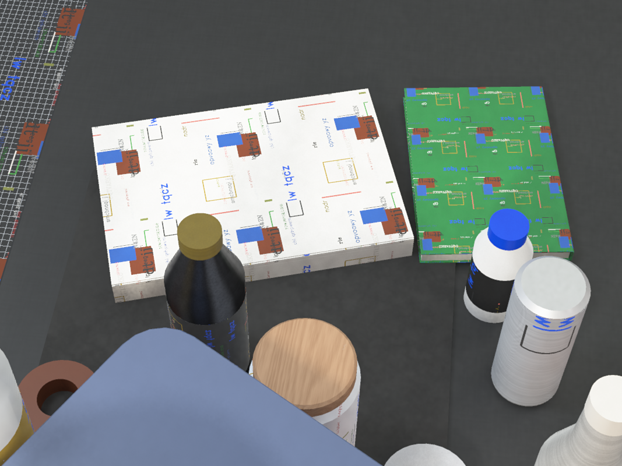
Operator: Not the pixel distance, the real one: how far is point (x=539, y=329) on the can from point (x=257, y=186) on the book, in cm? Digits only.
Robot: 29.3
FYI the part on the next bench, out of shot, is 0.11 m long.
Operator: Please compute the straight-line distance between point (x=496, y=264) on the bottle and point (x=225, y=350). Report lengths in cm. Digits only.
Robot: 21.6
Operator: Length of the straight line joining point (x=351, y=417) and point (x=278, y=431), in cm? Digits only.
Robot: 9.8
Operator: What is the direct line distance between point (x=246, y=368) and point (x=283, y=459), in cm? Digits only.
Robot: 21.9
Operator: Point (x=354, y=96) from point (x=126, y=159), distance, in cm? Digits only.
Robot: 21.1
